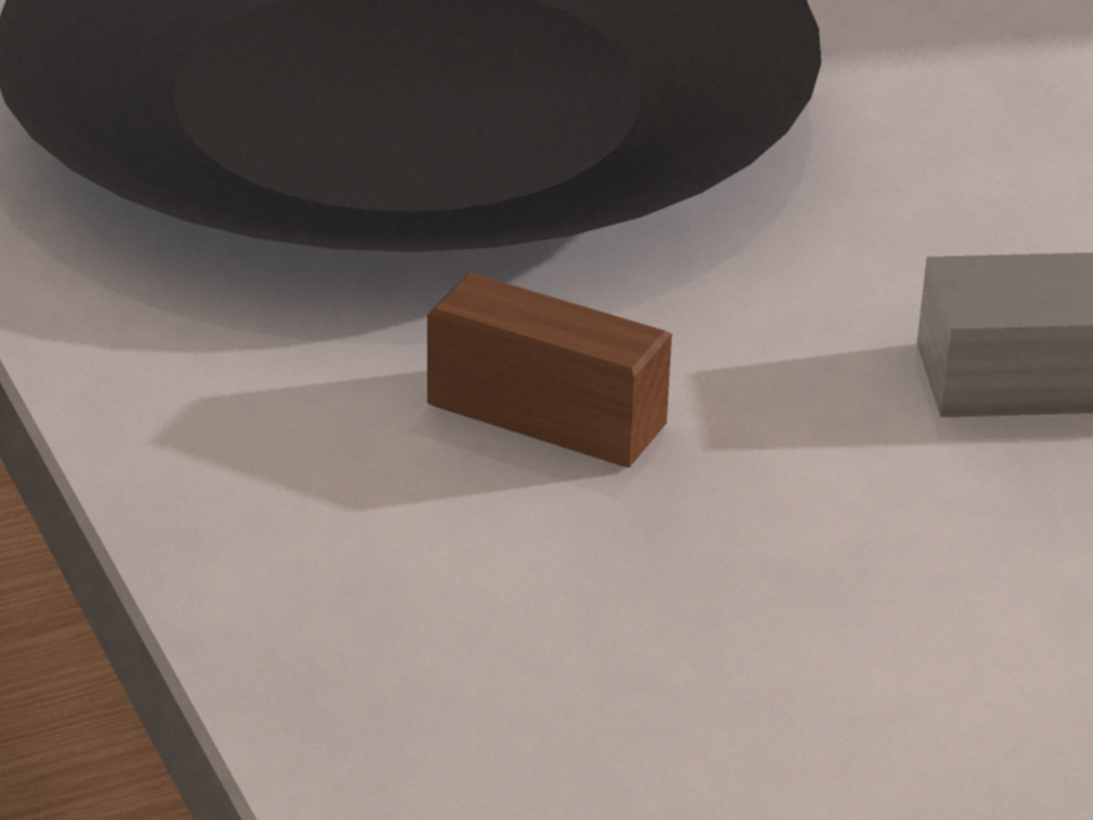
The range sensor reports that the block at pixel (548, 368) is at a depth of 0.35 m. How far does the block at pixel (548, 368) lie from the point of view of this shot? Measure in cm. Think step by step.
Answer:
Depth = 35.0 cm (your figure)
No estimate is needed, so the answer is 35.0 cm.
